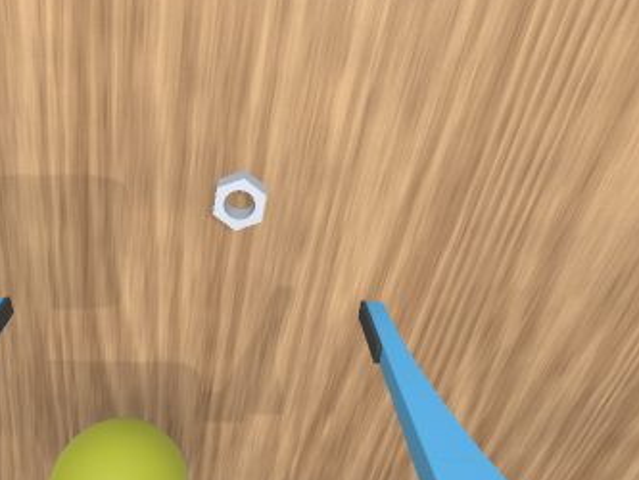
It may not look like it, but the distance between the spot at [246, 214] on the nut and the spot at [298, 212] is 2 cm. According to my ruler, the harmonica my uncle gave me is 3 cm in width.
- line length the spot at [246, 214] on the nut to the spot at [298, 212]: 2 cm
